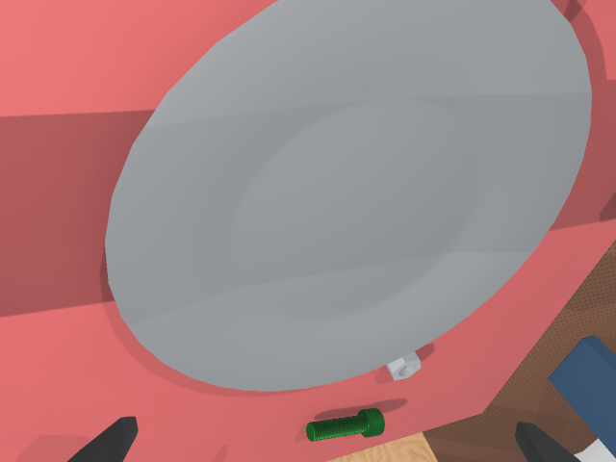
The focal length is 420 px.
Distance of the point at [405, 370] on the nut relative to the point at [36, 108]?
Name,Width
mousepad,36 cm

As the crow flies, the point at [405, 370] on the nut to the point at [36, 108] is 33 cm.

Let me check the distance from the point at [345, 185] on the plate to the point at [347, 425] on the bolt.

Between the point at [345, 185] on the plate and the point at [347, 425] on the bolt, the distance is 26 cm.

